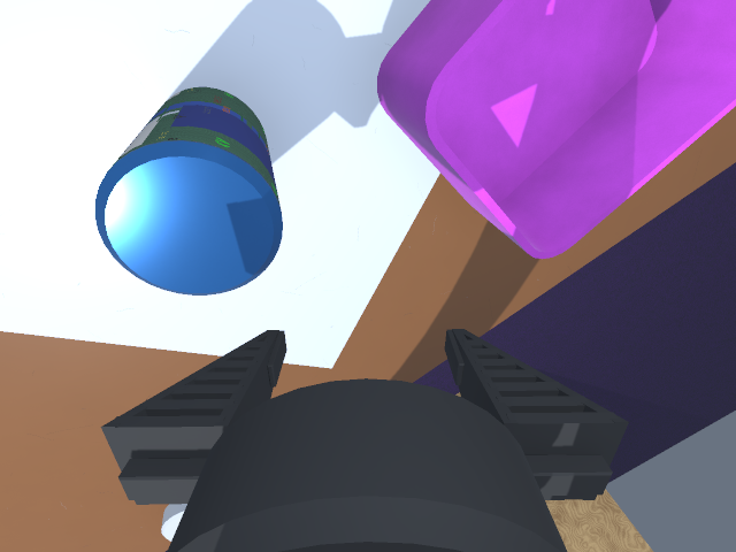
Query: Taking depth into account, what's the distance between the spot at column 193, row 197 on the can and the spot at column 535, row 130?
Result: Straight line: 265 millimeters.
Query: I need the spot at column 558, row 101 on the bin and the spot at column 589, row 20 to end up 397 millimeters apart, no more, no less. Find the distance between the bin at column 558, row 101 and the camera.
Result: 282 millimeters.
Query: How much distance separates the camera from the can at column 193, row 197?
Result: Estimated at 133 millimeters.
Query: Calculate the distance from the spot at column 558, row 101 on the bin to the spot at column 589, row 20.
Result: Approximately 52 millimeters.
